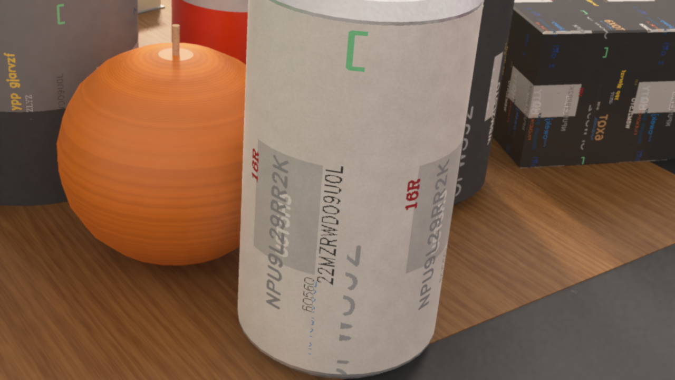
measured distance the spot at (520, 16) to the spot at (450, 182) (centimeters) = 17
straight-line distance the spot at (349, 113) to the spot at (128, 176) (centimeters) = 8.9
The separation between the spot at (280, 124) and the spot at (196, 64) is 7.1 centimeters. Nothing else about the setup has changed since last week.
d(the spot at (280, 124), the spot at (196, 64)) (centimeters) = 7.1
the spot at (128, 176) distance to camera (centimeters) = 32.2
